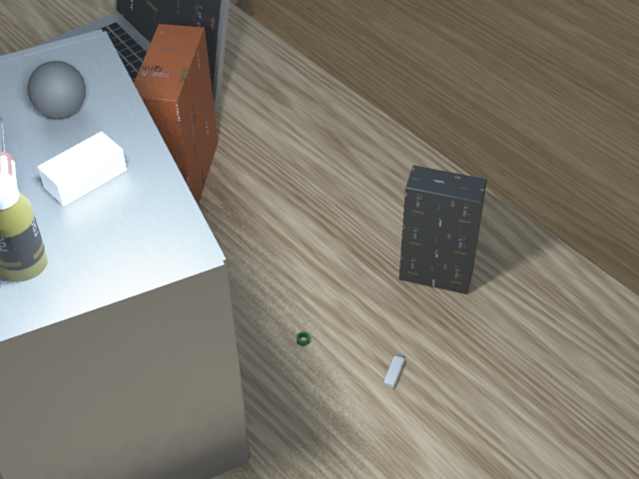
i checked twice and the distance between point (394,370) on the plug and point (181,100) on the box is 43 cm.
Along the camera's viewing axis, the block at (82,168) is 93.5 cm out.
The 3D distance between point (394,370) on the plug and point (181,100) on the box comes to 43 cm.
